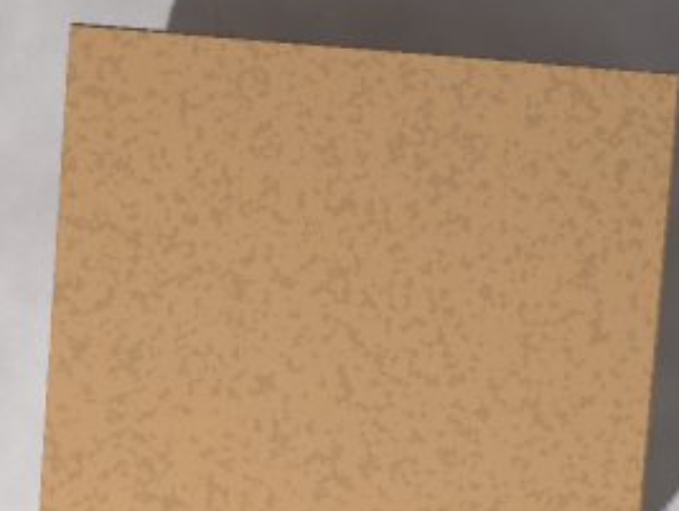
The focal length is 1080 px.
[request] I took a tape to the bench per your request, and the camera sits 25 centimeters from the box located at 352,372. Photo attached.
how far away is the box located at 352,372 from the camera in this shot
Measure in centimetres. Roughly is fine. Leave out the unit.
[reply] 25
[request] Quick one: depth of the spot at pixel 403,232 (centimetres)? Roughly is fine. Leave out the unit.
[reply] 24
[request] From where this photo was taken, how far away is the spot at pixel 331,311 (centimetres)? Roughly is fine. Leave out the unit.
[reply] 25
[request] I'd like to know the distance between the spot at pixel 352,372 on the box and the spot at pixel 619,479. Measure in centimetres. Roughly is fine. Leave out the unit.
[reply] 7
